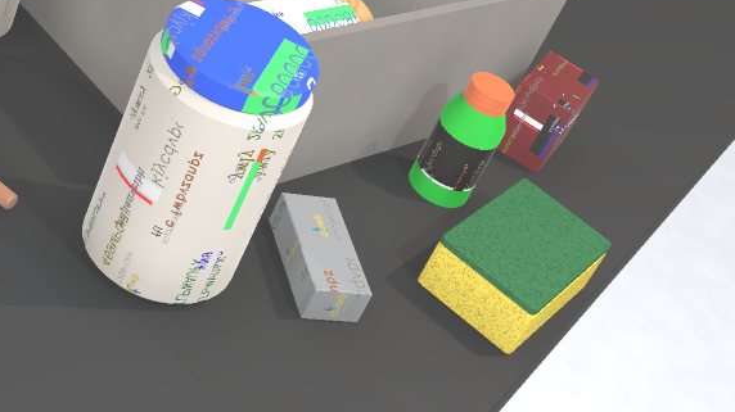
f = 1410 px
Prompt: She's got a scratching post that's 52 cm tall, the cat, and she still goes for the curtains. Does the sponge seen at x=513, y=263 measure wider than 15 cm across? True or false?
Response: false

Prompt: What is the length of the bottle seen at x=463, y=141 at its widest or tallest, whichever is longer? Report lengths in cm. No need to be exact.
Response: 9

